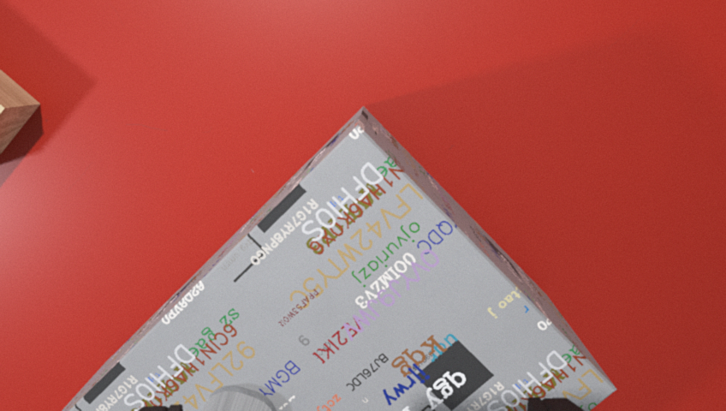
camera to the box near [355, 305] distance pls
Approx. 0.191 m.
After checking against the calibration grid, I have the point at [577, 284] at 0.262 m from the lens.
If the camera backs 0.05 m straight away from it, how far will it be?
0.312 m.
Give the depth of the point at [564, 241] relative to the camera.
Approx. 0.258 m.
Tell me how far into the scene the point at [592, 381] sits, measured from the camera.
Approx. 0.185 m.
